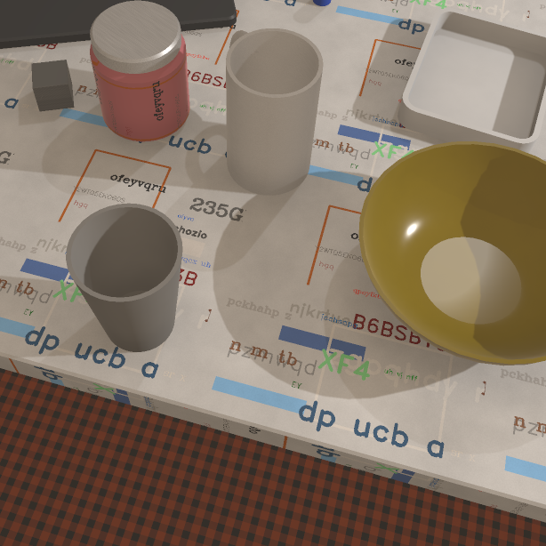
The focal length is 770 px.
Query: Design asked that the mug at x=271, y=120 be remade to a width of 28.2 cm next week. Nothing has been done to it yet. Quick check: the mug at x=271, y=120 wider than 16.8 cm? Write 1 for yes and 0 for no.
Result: 0
